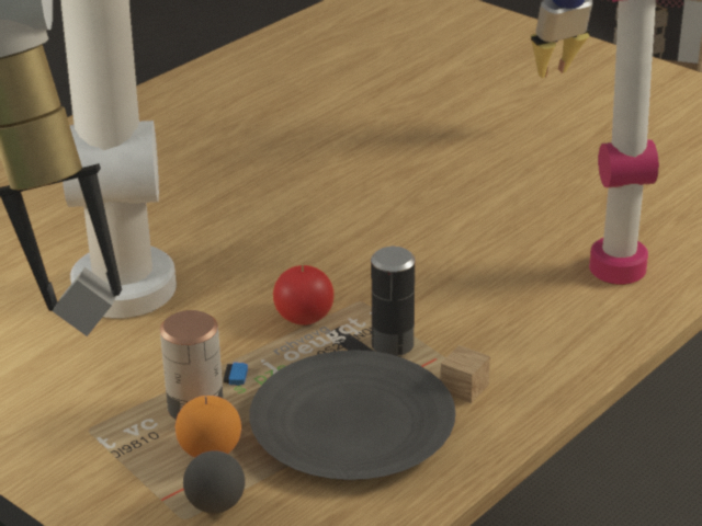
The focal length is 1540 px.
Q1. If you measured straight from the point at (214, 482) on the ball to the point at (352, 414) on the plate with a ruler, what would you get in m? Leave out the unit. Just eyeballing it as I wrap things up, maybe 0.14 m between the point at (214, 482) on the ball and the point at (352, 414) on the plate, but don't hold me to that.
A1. 0.23

